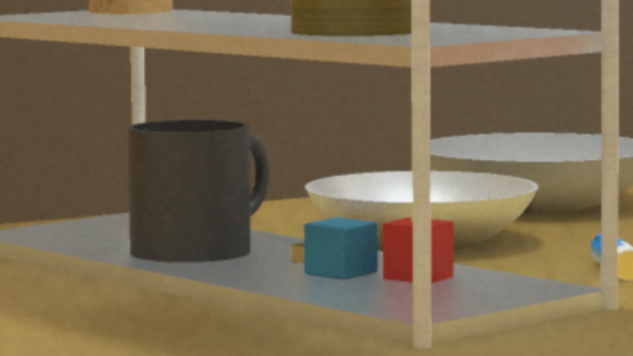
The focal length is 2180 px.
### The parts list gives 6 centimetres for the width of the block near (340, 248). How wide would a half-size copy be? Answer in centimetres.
It works out to 3 cm.

